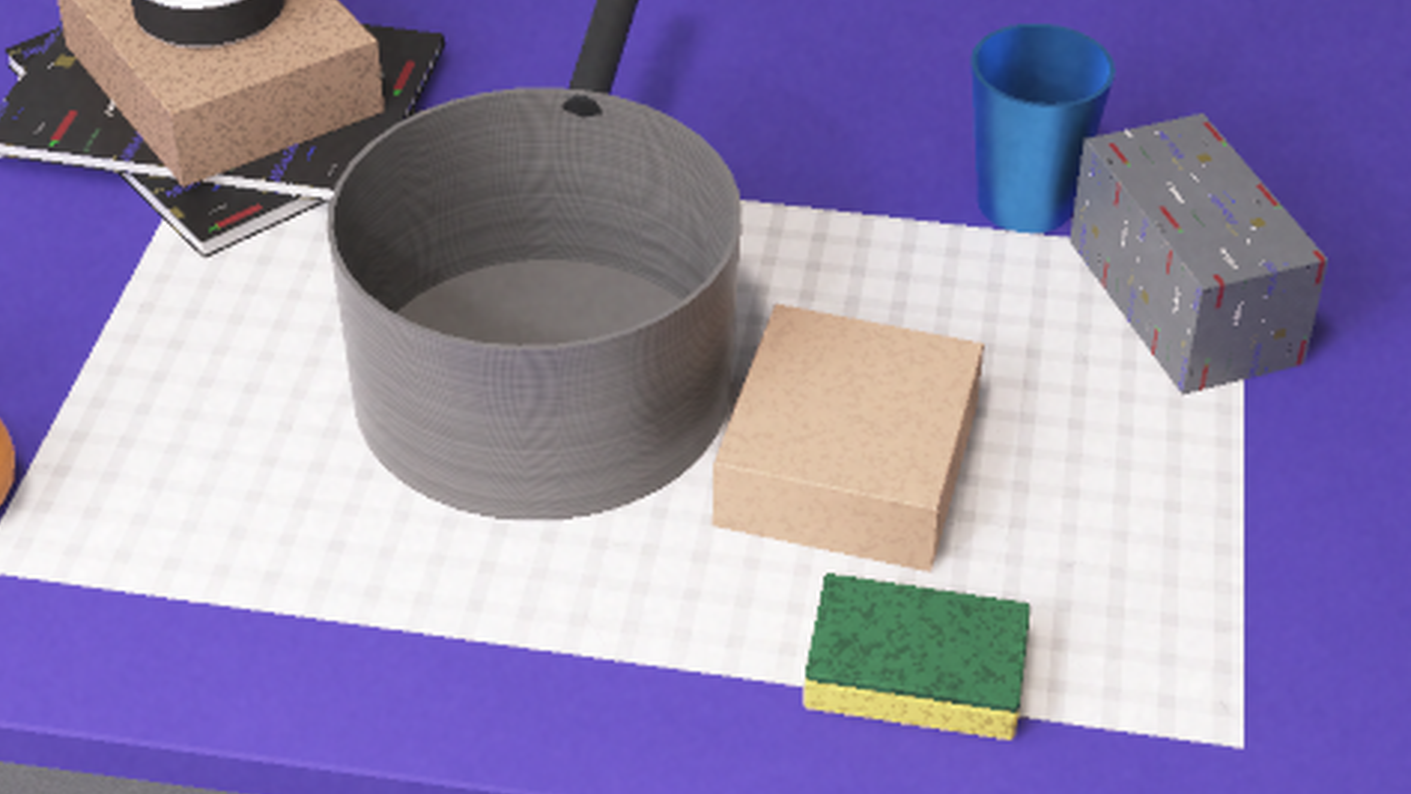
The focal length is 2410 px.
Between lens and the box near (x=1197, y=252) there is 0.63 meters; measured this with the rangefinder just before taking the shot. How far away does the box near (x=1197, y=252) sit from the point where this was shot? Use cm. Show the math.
Distance from the camera = 63.0 cm, as given
So the depth is 63.0 cm.
